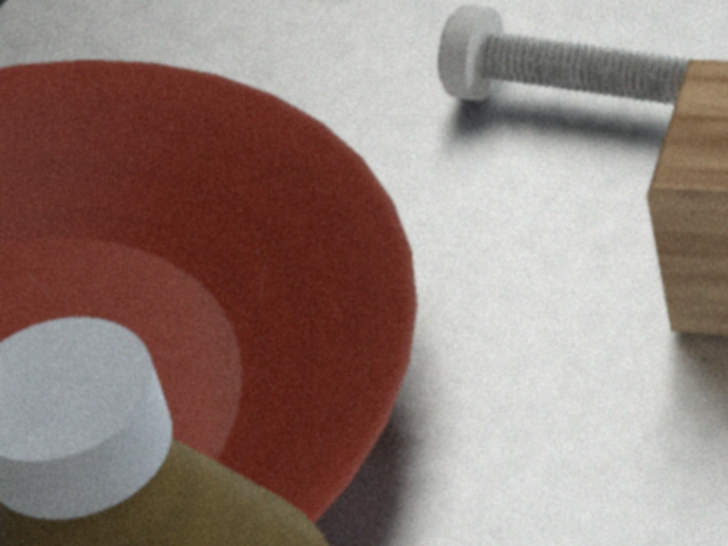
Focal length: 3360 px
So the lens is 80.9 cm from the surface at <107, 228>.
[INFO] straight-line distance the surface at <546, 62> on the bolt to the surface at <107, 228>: 11.3 cm
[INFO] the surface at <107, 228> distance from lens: 80.9 cm
